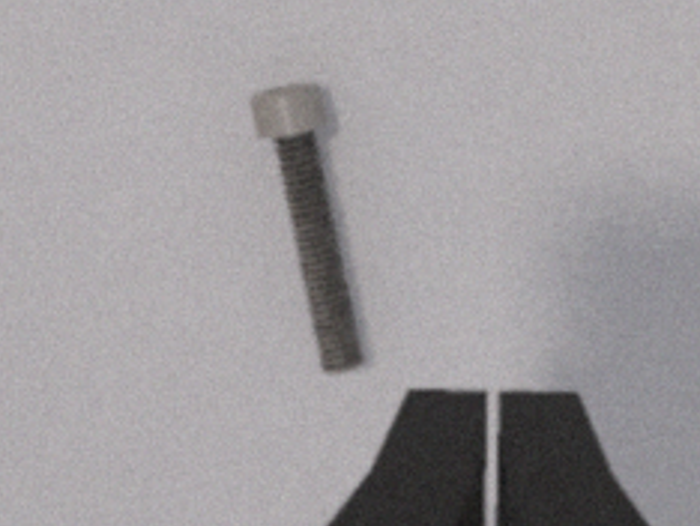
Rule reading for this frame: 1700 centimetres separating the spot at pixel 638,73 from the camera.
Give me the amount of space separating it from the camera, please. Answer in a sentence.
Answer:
It looks closer to 20.9 centimetres, so I'd double-check that 1700 centimetres.
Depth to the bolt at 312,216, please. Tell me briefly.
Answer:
21.5 centimetres from the camera.
